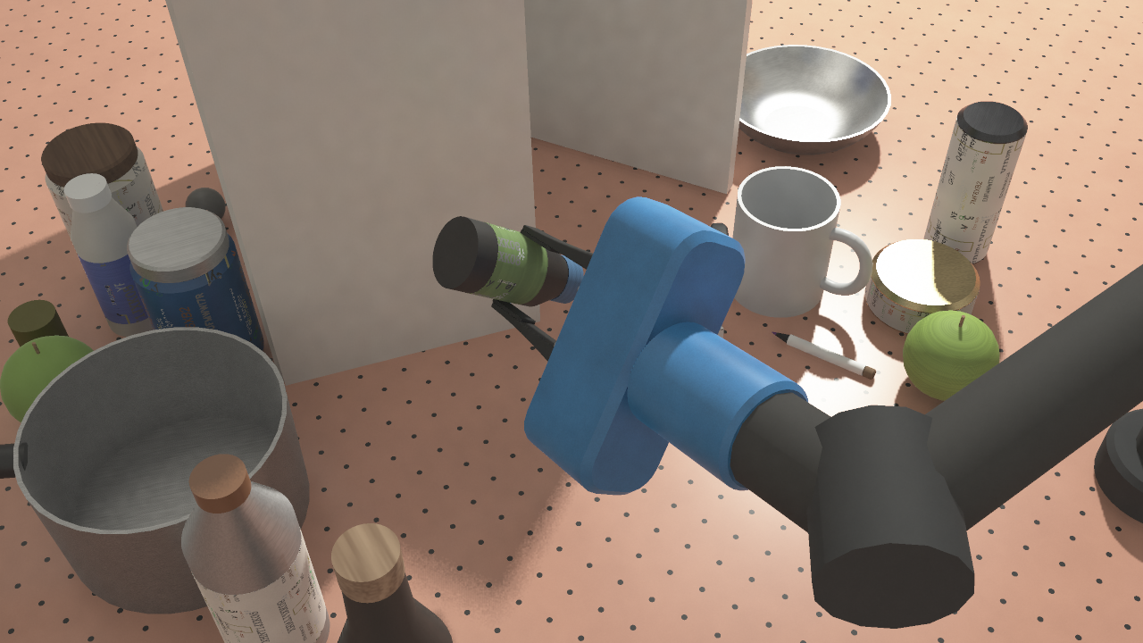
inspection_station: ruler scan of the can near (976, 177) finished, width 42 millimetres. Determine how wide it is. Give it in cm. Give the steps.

Physical size ≈ 4.2 cm, as given
So the width is 4.2 cm.
